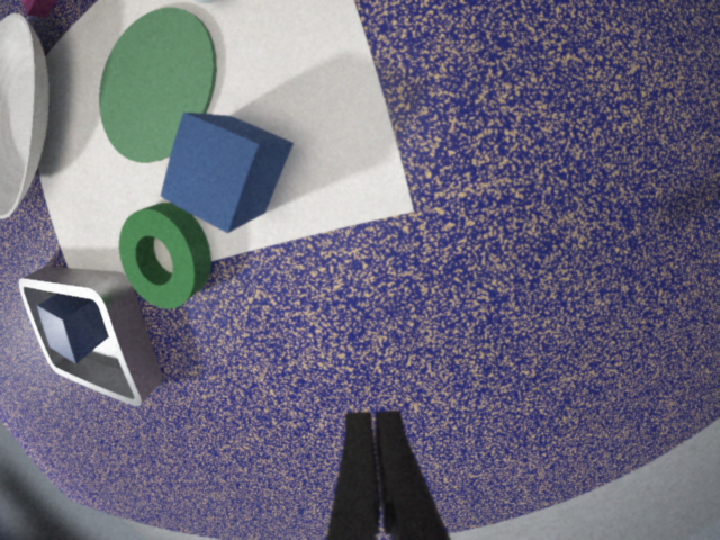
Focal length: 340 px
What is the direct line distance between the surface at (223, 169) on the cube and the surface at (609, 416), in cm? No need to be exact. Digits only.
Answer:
30
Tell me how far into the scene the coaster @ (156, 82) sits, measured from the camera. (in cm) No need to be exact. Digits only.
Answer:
15
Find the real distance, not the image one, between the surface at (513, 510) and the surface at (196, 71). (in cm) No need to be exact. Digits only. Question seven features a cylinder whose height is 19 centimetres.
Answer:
43
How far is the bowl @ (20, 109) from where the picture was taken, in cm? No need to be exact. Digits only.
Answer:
17
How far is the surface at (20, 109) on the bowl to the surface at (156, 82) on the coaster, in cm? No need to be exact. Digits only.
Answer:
19
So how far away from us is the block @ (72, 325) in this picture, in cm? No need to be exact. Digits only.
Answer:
19
